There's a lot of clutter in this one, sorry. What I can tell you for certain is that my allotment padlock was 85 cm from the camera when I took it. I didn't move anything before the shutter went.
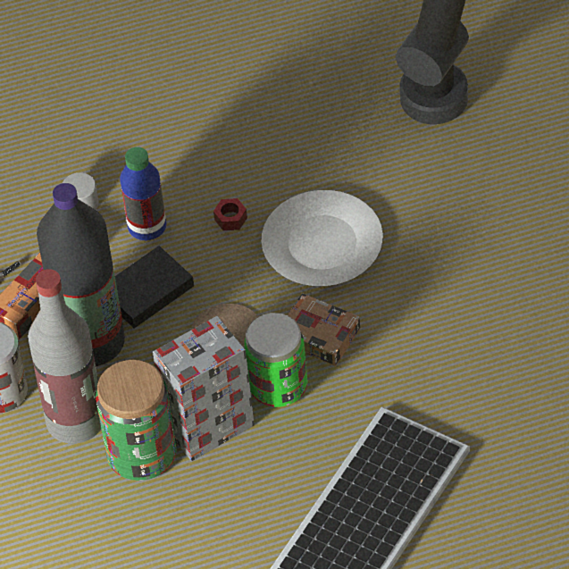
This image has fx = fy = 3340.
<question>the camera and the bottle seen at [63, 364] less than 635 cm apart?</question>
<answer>Yes.</answer>
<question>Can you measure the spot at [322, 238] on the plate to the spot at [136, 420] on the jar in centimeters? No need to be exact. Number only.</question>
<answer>46</answer>
